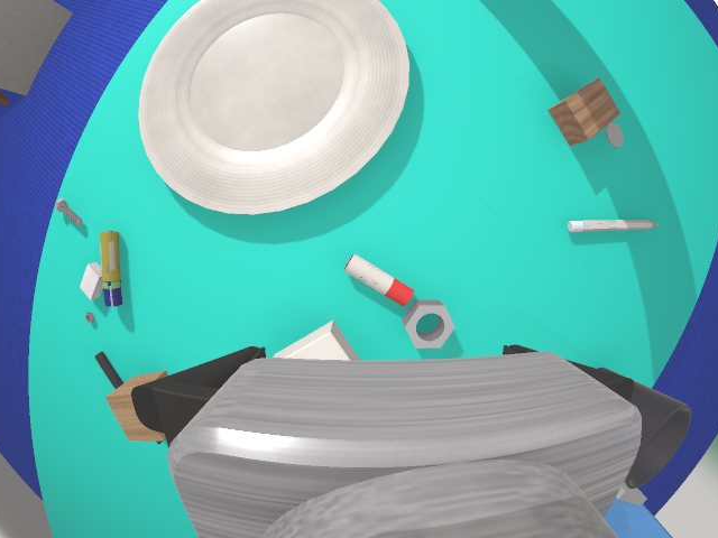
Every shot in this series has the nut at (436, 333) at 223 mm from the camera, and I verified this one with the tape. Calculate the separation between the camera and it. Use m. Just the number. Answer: 0.223
